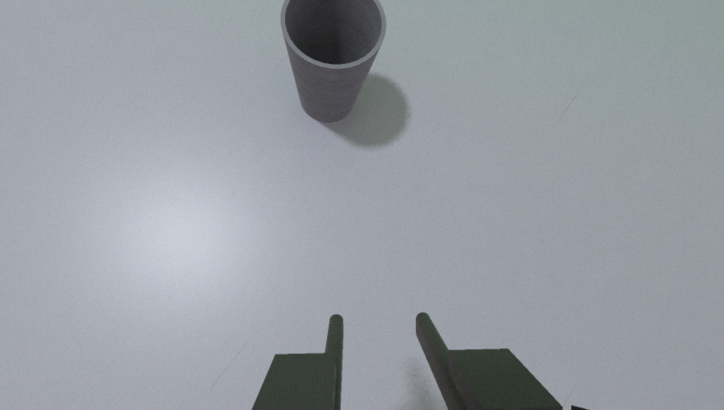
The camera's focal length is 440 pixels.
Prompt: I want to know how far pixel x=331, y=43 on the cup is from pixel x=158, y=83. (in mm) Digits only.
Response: 155

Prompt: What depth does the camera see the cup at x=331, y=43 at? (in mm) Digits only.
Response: 362

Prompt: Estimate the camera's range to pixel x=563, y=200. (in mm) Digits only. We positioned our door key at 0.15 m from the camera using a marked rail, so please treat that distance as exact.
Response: 403

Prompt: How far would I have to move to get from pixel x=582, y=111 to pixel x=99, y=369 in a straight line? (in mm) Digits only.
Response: 469

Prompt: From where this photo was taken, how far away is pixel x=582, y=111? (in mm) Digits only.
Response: 426

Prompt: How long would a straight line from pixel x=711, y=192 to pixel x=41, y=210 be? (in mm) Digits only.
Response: 591

